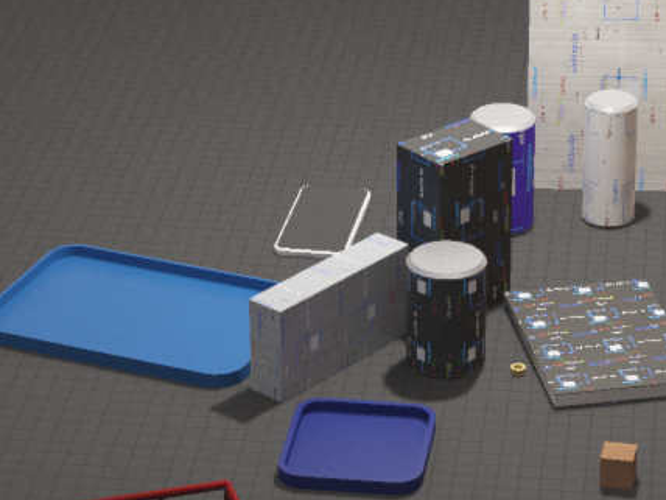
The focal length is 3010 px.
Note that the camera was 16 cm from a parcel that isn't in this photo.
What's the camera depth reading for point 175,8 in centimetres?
It's about 360 cm away.
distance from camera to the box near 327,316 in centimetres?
The camera is 275 cm from the box near 327,316.
